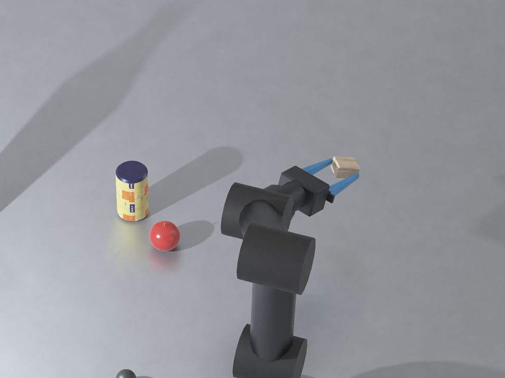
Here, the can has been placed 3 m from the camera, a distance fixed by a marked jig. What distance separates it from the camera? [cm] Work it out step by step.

Distance from the camera ≈ 300.0 cm (given)
So the depth is 300.0 cm.
